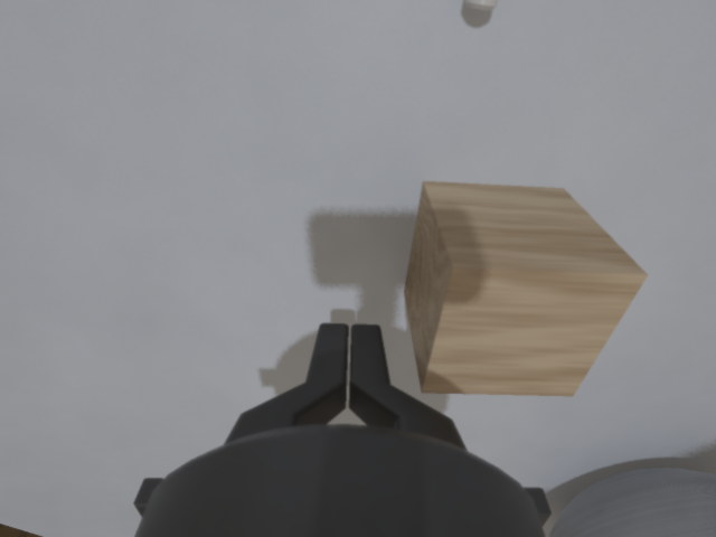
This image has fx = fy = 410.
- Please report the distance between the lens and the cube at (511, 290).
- 9.5 cm
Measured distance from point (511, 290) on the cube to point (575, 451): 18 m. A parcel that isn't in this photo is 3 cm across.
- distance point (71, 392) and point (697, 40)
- 26.1 cm
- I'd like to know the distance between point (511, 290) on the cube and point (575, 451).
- That 18 m doesn't fit this picture. I'd estimate 18.5 cm.
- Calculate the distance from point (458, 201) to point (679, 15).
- 7 cm
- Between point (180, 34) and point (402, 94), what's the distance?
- 5.9 cm
